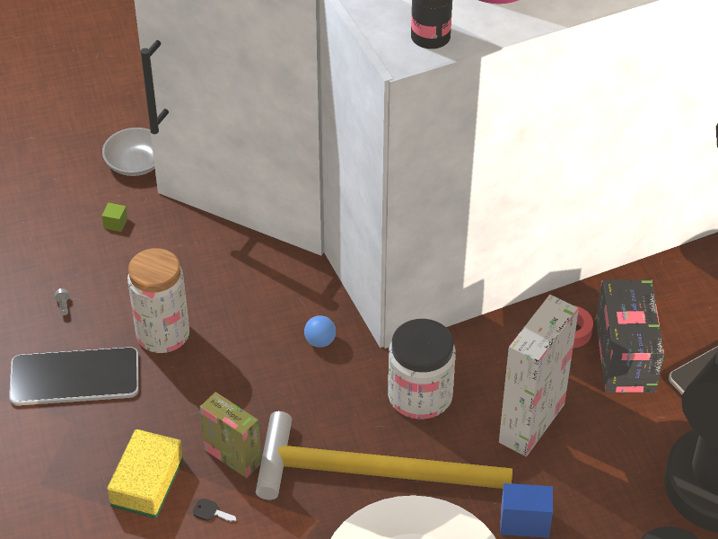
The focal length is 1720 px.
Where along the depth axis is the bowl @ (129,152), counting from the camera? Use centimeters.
240
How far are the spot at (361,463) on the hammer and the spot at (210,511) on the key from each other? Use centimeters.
18
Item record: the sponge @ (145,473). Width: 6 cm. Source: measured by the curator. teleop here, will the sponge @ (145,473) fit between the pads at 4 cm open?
No.
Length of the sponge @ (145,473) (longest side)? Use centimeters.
9
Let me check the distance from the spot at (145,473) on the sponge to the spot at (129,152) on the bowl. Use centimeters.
53
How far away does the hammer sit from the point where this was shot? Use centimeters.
187
